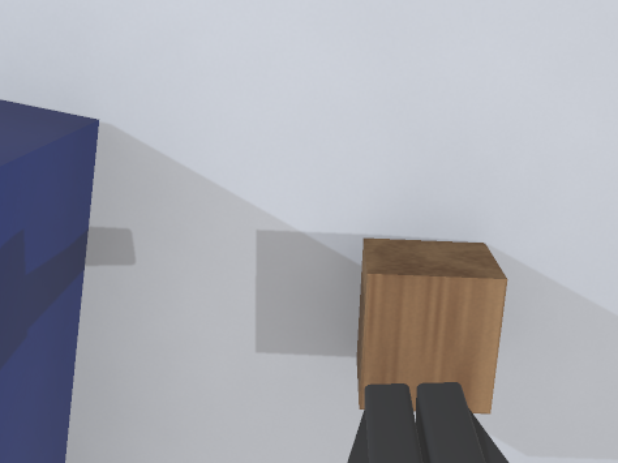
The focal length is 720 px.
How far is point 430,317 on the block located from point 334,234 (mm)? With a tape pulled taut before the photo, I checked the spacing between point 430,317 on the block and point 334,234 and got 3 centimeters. 30 mm
